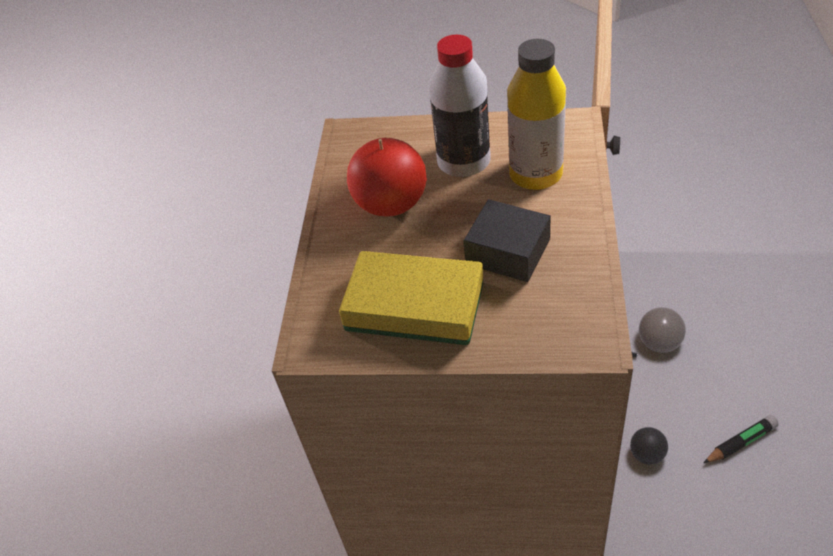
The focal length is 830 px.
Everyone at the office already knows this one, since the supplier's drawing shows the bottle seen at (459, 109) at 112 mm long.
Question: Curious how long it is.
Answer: 112 mm

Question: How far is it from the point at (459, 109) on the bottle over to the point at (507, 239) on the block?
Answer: Around 109 mm

